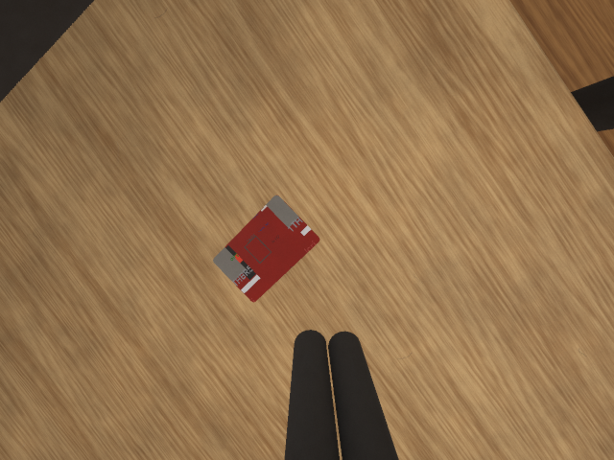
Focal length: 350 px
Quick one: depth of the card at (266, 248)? 307 millimetres
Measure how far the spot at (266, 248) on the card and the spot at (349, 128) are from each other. 121 millimetres
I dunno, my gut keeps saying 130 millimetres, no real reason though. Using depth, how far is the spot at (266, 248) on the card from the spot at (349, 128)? 121 millimetres
